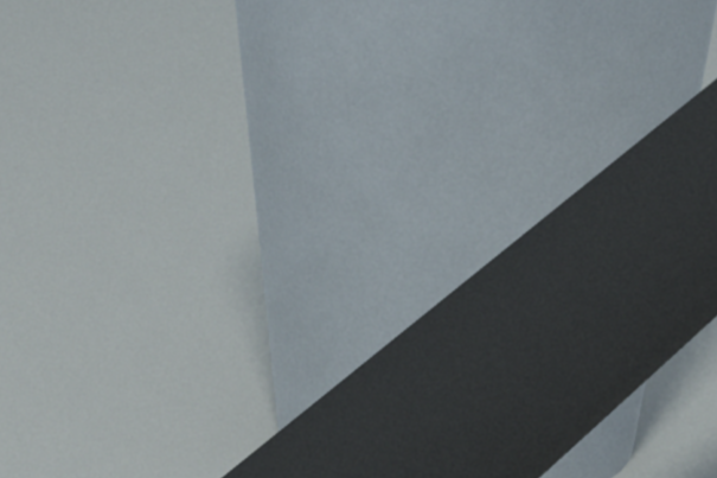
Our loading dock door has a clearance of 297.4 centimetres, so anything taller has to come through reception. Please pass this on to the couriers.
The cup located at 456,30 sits 44.6 centimetres from the camera.
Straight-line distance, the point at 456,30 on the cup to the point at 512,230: 3 centimetres.
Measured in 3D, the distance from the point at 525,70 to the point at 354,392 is 9.9 centimetres.
